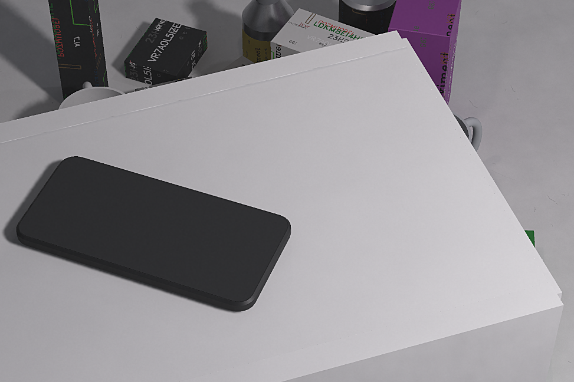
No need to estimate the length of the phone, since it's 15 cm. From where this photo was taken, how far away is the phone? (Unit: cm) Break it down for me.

Real span ~ 15.0 cm (as stated)
Edges: (38, 194), (273, 268)
Apparent span = sqrt((273 - 38)**2 + (268 - 194)**2) = 246 px
Focal length ~ 1440 px
Depth = focal length * real span / apparent span = 1440 * 15.0 / 246 = 87.8 cm
